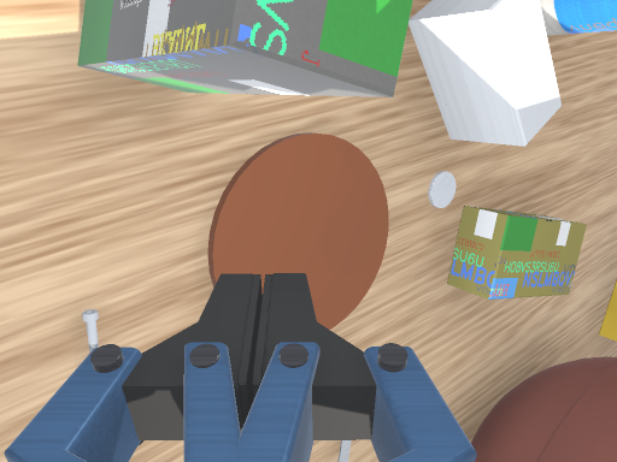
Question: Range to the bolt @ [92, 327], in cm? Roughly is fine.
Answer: ~16 cm

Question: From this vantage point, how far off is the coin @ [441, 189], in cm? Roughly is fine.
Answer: ~25 cm

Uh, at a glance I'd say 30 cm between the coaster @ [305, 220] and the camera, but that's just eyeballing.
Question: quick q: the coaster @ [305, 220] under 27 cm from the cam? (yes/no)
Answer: yes

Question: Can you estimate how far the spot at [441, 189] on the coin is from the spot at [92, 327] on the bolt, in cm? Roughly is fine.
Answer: ~17 cm

